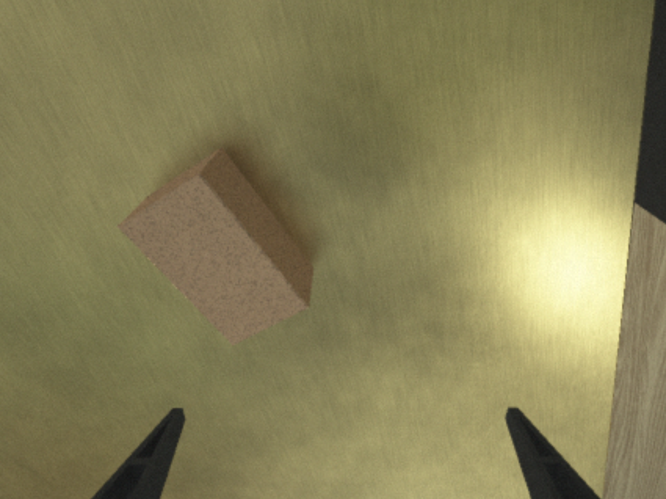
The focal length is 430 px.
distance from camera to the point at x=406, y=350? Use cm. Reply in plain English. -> The camera is separated from the point at x=406, y=350 by 27.3 cm.
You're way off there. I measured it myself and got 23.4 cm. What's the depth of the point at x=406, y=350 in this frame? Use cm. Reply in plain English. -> The distance between the lens and the point at x=406, y=350 is 23.4 cm.
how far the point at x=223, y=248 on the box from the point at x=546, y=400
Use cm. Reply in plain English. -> The straight-line distance between the point at x=223, y=248 on the box and the point at x=546, y=400 is 20.7 cm.
